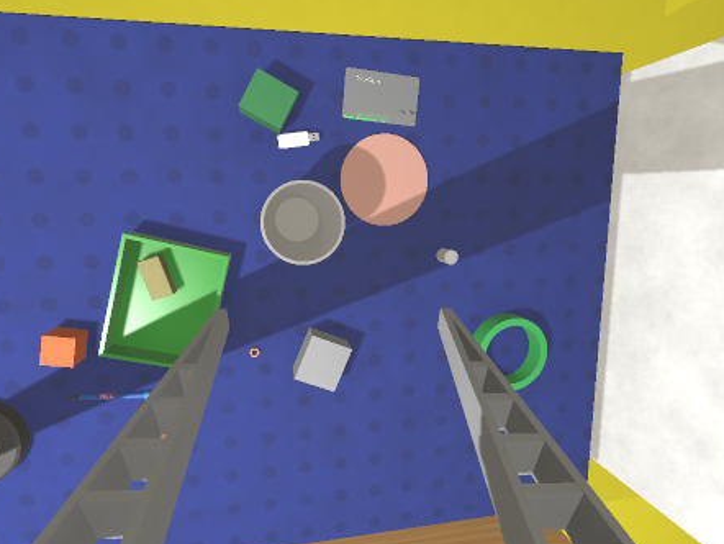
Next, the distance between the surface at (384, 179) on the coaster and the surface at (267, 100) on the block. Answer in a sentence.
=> That's roughly 15 cm.
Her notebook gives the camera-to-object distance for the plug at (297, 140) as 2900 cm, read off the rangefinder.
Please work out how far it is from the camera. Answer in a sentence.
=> That 2900 cm doesn't fit this picture. I'd estimate 45 cm.
